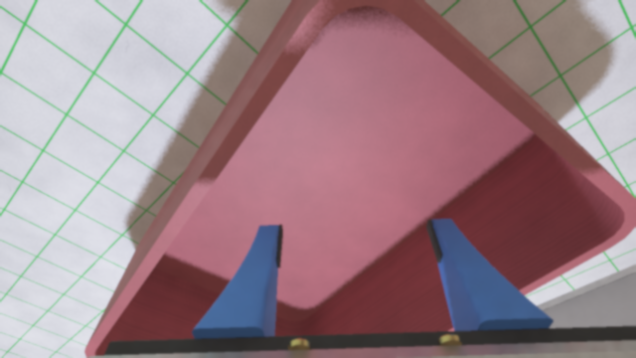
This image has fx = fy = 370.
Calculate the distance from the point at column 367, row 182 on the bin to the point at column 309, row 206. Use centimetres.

4

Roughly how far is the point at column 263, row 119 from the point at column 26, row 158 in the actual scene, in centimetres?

14.4

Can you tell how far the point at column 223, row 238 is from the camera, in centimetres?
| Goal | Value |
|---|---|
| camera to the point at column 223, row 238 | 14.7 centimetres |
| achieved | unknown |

25.1

